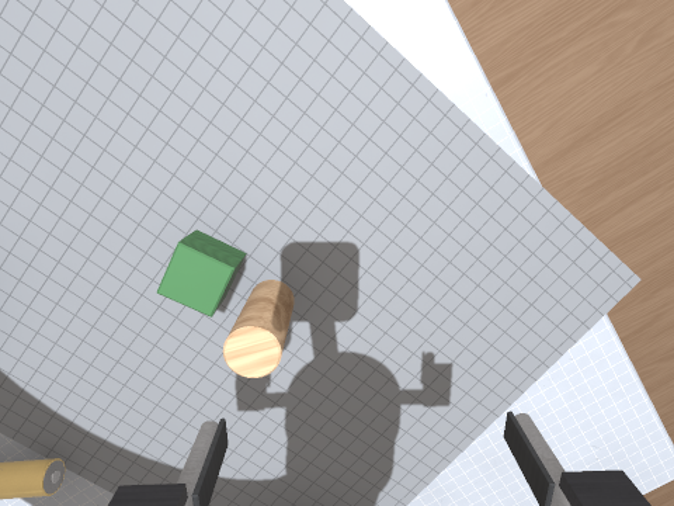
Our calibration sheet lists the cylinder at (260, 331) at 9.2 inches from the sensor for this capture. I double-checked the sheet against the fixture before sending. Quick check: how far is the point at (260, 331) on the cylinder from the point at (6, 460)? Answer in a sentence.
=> The vector from the point at (260, 331) on the cylinder to the point at (6, 460) has a length of 11.7 inches.
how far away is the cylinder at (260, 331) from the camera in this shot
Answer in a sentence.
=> The scene depth at the cylinder at (260, 331) is 9.2 inches.
